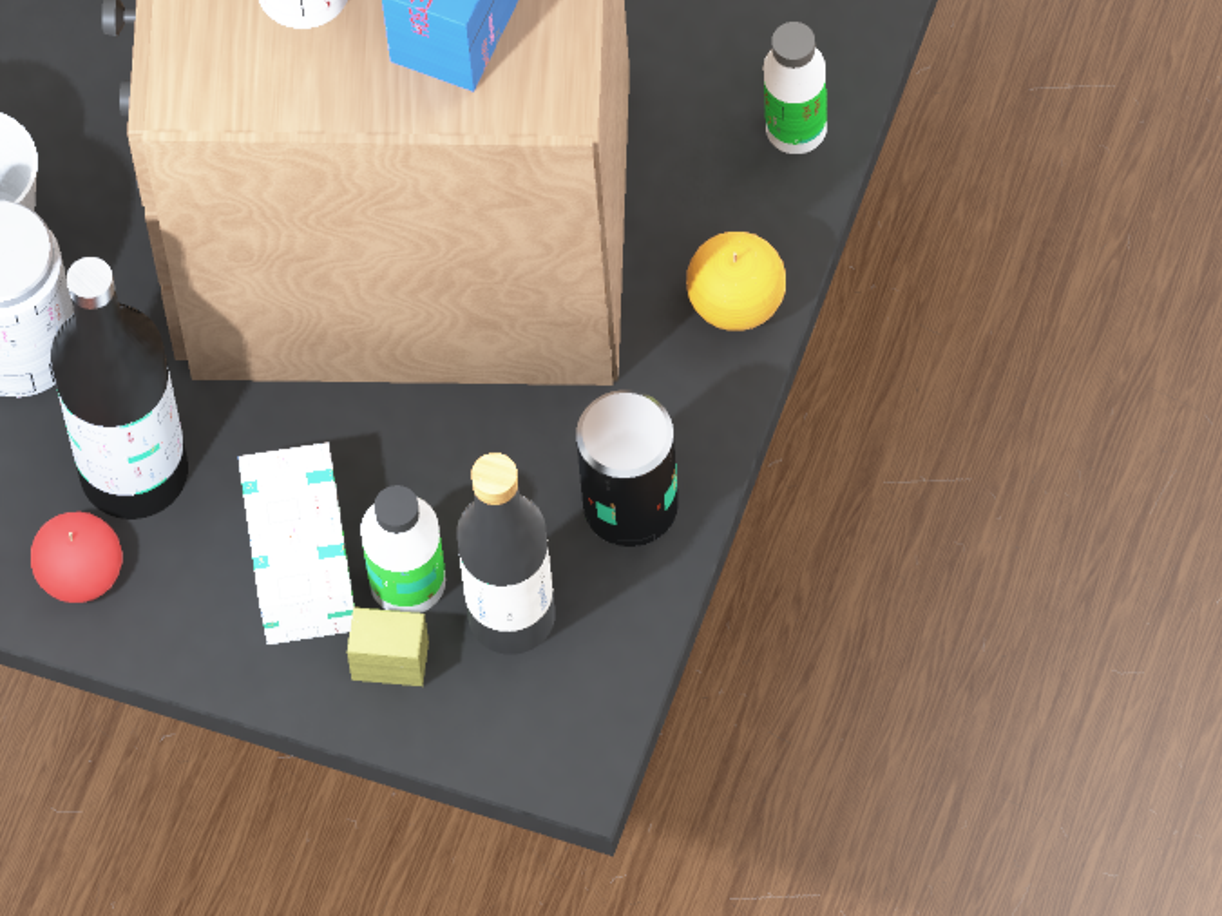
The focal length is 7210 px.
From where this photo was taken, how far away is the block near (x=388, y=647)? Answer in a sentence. The camera is separated from the block near (x=388, y=647) by 490 centimeters.
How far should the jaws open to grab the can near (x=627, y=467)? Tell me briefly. The width of the can near (x=627, y=467) is 6 centimeters.
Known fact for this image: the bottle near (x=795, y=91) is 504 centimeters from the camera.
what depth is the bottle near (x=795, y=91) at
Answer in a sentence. Seen from the camera, the bottle near (x=795, y=91) lies at a depth of 504 centimeters.
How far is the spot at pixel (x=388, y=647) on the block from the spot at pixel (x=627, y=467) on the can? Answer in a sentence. The 3D distance between the spot at pixel (x=388, y=647) on the block and the spot at pixel (x=627, y=467) on the can comes to 20 centimeters.
